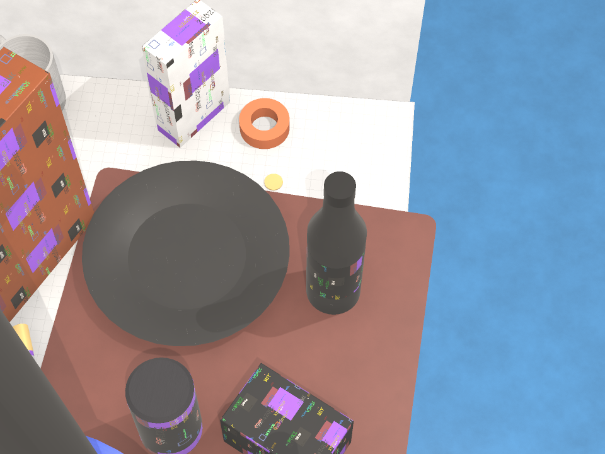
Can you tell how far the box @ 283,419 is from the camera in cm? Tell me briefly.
Around 115.8 centimetres.

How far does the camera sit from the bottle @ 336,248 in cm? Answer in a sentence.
It's about 115.6 centimetres away.

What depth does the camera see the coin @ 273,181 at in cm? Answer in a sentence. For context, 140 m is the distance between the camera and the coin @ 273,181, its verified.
Roughly 136.5 centimetres. The 140 m figure must have the wrong number or unit.

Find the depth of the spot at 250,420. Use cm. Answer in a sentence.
I'd estimate 115.7 centimetres.

